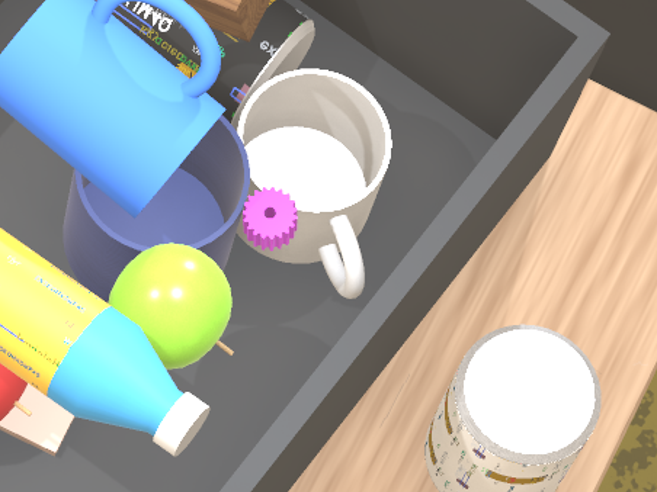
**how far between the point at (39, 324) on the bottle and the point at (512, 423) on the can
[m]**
~0.25 meters.

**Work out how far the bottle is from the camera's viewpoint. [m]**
~1.93 meters.

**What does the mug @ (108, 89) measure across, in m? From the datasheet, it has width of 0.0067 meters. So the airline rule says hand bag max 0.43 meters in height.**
0.0067 meters can't be right. It looks like about 0.1 meters.

